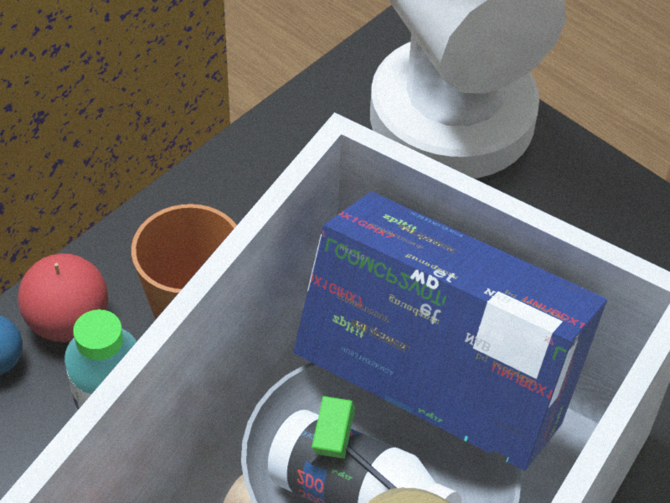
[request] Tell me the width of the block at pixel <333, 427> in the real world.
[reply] about 2 centimetres
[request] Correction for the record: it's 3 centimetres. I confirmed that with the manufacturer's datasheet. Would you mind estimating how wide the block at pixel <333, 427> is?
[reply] 3 centimetres
